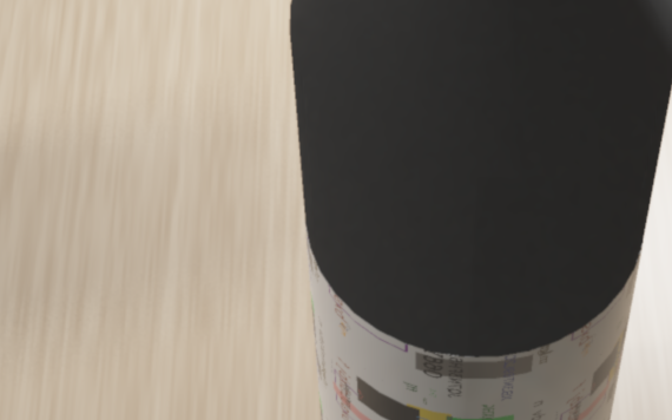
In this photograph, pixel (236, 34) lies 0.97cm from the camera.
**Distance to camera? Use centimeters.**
It looks closer to 71.6cm, so I'd double-check that 0.97cm.

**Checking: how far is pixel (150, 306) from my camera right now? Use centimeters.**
Roughly 65.1cm

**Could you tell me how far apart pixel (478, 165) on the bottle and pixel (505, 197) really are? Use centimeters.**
Roughly 1.2cm

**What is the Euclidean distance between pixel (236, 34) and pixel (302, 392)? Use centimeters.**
Roughly 15.6cm

